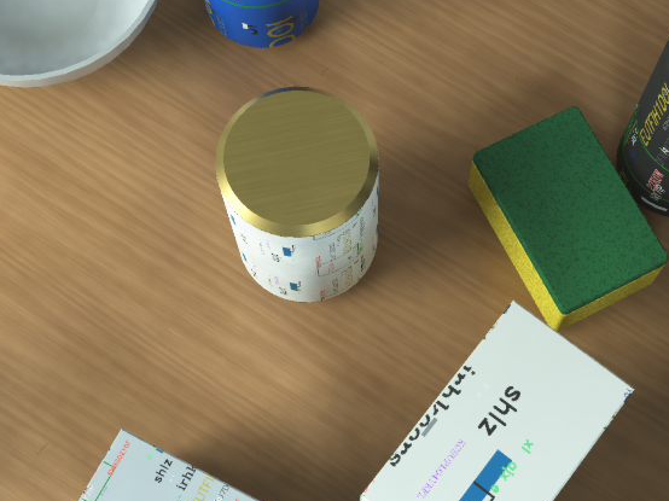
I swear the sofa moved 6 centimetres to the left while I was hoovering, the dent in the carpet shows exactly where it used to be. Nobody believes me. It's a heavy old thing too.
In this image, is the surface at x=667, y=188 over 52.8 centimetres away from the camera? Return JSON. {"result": true}
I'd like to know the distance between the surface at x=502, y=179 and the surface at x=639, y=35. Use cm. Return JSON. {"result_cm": 14.2}
